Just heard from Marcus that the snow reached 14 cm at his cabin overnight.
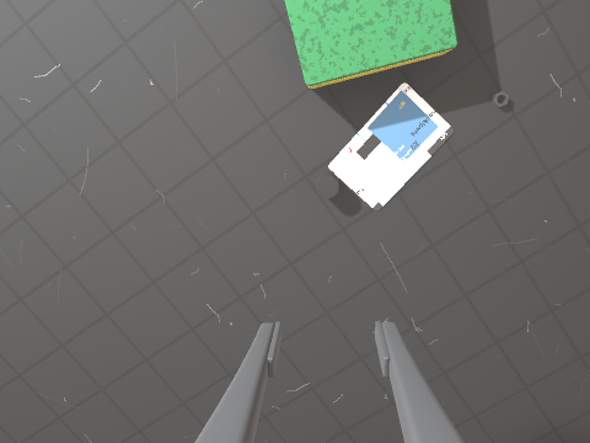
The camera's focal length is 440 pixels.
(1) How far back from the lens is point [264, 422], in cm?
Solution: around 41 cm
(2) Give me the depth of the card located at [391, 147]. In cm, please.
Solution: around 34 cm
